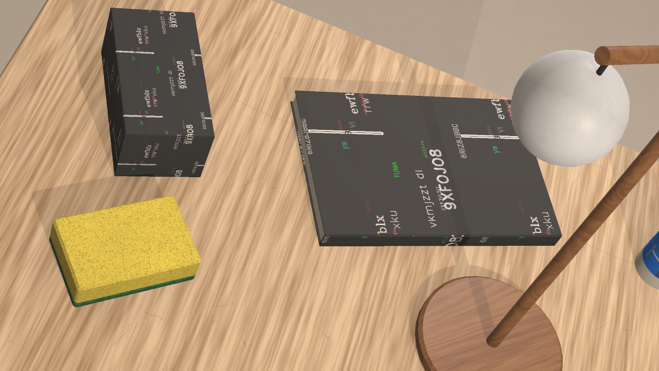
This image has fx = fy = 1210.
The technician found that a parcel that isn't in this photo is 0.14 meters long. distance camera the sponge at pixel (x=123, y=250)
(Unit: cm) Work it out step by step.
Actual span ≈ 10.7 cm
Endpoints: (58, 265), (189, 233)
Apparent span = √((189 − 58)² + (265 − 233)²) = 135 px
Distance = focal length × actual span ÷ apparent span = 1210 × 10.7 ÷ 135 = 95.9 cm
